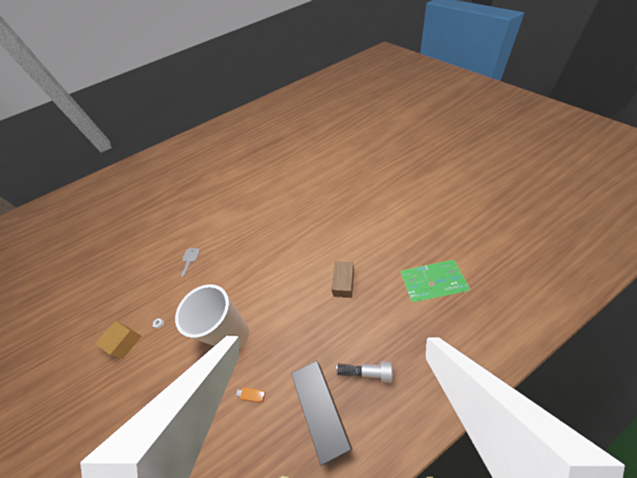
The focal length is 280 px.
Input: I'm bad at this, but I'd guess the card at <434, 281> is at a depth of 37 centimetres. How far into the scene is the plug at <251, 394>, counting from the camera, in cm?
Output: 35.7 centimetres.
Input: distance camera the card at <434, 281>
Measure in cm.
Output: 41.7 centimetres.
